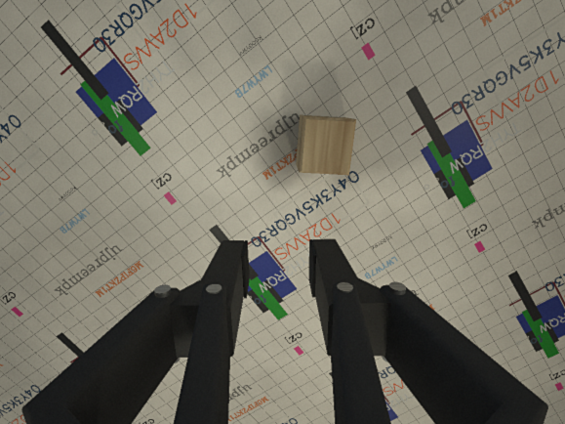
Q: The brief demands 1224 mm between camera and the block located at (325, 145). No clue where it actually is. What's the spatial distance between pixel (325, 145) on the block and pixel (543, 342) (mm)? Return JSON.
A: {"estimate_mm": 239}
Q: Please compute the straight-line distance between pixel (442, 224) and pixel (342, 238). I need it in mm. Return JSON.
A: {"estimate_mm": 69}
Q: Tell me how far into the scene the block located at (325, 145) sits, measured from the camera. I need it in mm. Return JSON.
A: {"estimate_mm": 173}
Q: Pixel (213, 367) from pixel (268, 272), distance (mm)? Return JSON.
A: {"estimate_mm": 165}
